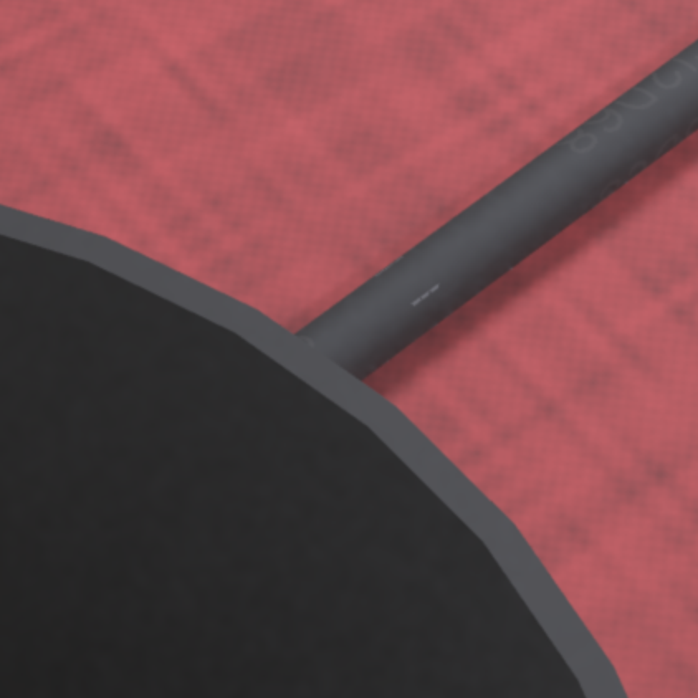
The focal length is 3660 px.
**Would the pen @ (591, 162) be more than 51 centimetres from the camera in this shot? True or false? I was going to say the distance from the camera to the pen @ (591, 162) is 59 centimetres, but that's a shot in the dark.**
False.

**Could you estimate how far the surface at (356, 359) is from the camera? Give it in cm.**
40.5 centimetres.

